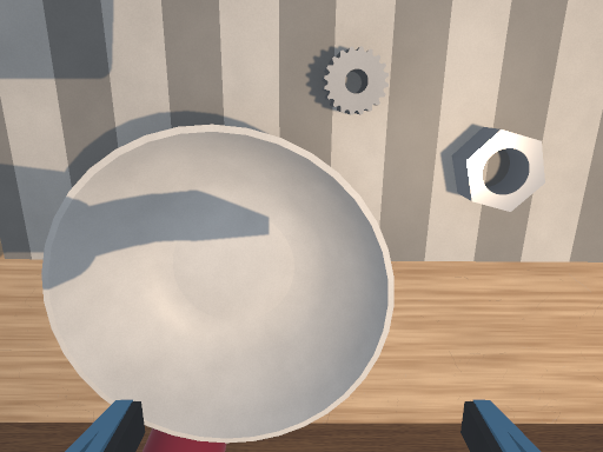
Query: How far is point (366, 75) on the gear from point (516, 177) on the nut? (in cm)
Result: 10
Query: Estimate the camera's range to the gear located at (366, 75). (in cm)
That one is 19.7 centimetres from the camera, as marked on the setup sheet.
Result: 19.7
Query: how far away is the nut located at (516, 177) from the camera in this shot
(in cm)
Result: 22.2
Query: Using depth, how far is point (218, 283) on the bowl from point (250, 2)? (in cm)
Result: 15.3
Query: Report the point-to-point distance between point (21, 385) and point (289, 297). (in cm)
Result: 18.8
